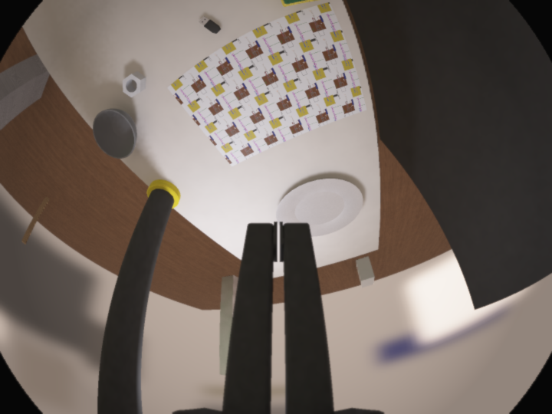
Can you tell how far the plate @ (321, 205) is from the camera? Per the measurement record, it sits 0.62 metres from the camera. 0.62 metres
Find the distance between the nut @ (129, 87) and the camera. ~0.275 metres
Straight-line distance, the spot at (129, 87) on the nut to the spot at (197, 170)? ~0.283 metres
